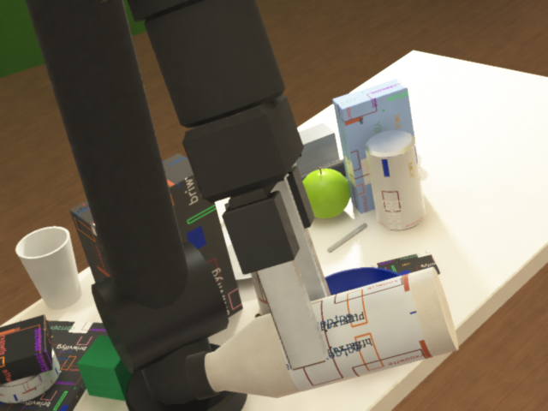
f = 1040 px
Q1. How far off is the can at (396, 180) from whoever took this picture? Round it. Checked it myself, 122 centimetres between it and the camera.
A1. 122 centimetres

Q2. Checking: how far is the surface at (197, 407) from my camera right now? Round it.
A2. 102 centimetres

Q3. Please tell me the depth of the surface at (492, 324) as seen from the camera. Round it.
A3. 238 centimetres

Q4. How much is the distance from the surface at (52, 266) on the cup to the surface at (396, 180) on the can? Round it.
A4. 41 centimetres

